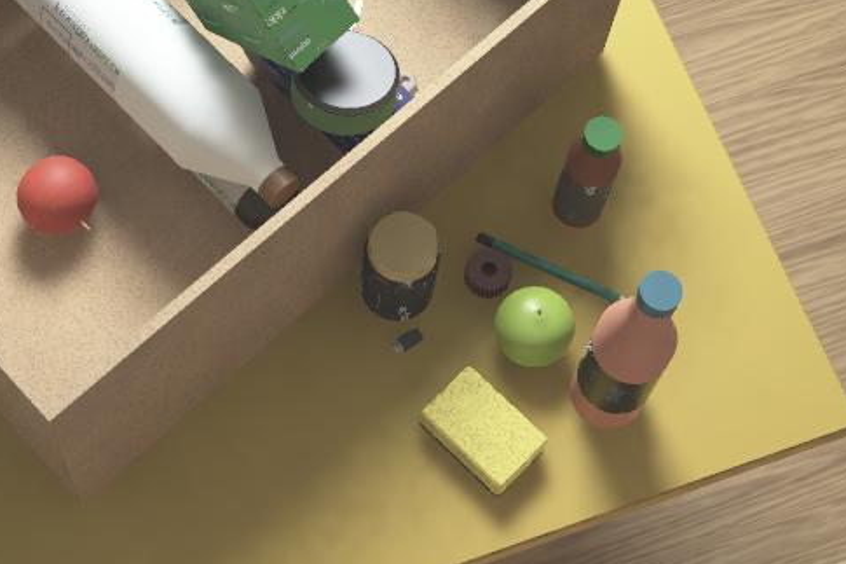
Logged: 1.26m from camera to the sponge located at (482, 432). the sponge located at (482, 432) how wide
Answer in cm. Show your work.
Distance from the camera = 126.0 cm (given)
Opposite edges: (455, 459), (510, 403)
Size in the image = sqrt((510 - 455)**2 + (459 - 403)**2) = 78 px
Focal length ~ 1790 px
Actual size = distance from the camera * size in the image / focal length = 126.0 * 78 / 1790 = 5.5 cm
